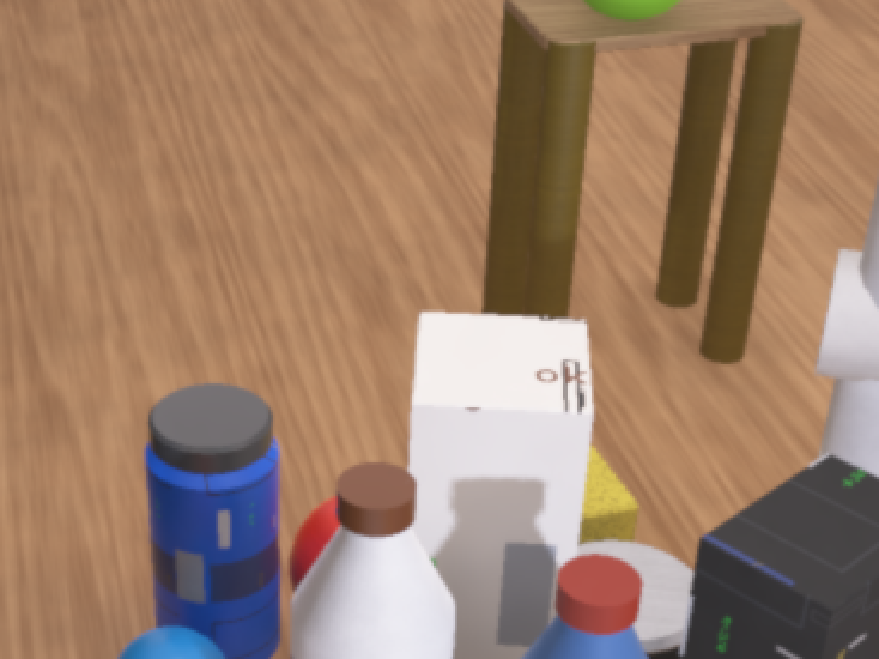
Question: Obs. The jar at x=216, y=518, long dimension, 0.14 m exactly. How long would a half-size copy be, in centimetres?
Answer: 7 centimetres

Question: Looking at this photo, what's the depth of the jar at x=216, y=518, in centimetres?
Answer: 83.4 centimetres

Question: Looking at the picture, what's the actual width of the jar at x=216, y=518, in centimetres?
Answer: 6.4 centimetres

